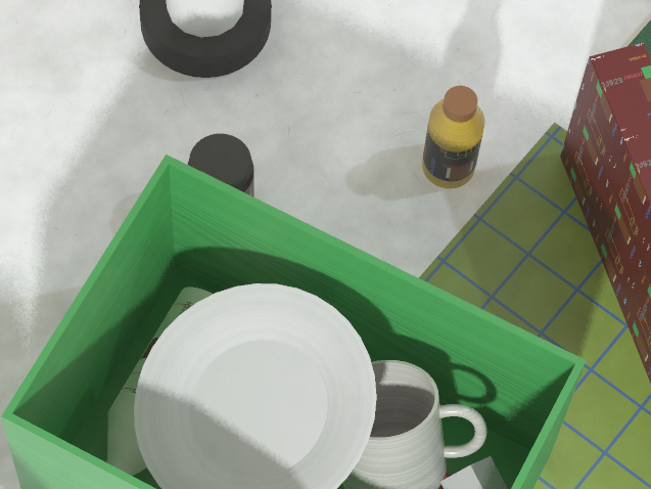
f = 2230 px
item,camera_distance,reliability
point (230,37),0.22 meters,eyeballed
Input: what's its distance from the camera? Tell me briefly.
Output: The depth of point (230,37) is 2.09 meters.
